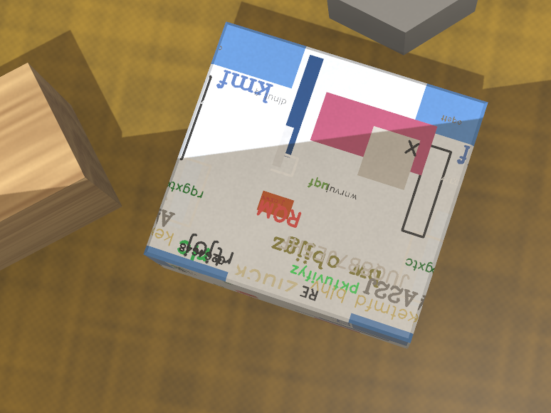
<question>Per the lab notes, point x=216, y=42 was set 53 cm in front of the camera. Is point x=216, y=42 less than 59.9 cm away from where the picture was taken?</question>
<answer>Yep</answer>
